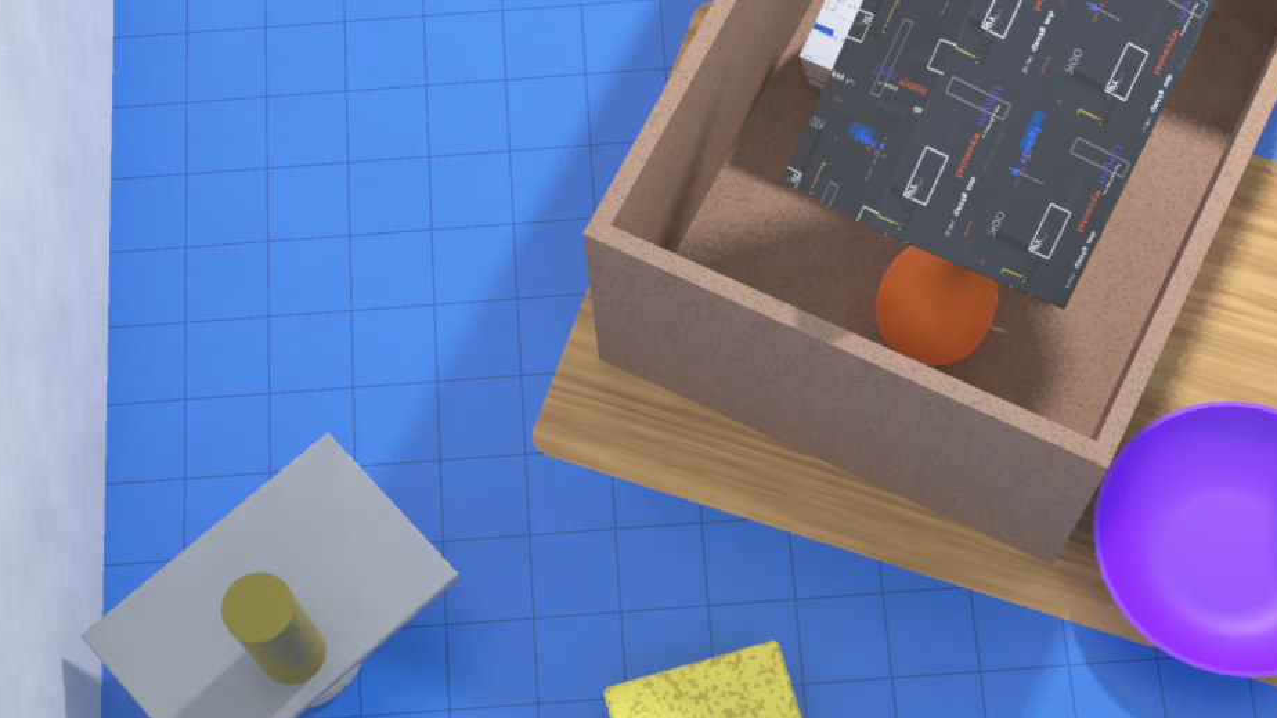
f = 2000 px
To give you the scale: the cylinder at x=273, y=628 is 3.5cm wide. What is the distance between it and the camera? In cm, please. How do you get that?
Real size = 3.5 cm (given)
Edges: (247, 651), (301, 605)
Apparent size = √((301 − 247)² + (651 − 605)²) = 71 px
Distance = focal length × real size / apparent size = 2000 × 3.5 / 71 = 98.6 cm
